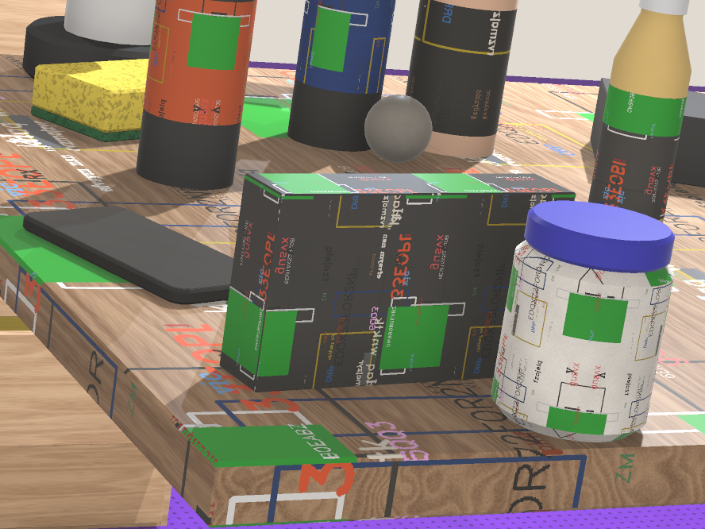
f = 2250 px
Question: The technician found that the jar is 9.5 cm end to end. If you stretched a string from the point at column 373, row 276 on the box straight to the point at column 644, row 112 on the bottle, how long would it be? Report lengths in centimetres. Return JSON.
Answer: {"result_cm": 32.5}

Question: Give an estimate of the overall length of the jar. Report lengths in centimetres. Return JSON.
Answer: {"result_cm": 9.5}

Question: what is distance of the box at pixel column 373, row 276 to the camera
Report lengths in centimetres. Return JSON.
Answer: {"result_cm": 87.4}

